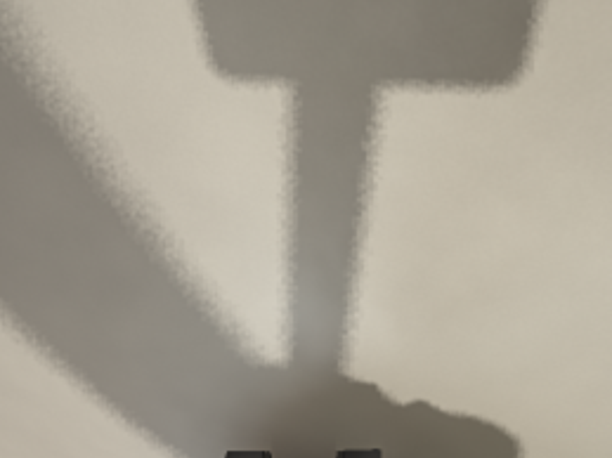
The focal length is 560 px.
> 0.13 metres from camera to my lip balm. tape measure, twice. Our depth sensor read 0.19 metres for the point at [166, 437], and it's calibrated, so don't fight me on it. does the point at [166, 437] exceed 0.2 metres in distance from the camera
No.
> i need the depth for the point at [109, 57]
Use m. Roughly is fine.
0.1
